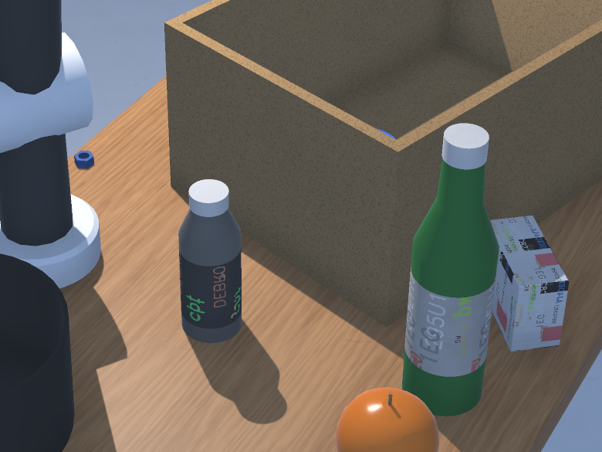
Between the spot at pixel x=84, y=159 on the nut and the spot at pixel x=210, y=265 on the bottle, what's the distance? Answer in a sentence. My estimate is 276 mm.
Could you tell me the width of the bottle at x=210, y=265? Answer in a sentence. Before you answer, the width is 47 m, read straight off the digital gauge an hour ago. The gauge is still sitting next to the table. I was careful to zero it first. That 47 m doesn't fit this picture. I'd estimate 47 mm.
